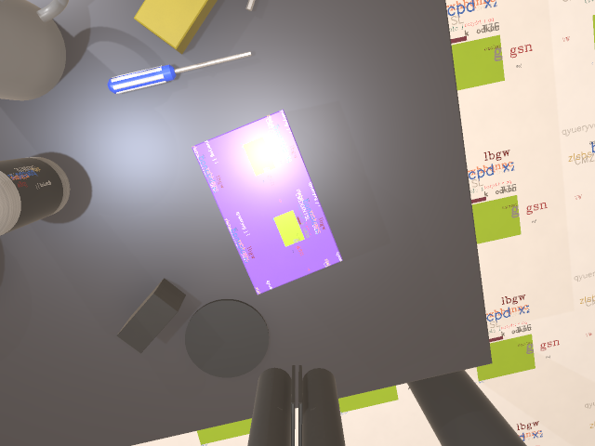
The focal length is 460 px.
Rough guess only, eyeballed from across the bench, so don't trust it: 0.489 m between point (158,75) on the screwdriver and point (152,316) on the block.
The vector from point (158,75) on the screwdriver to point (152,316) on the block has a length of 0.218 m.
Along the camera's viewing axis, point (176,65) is 0.423 m out.
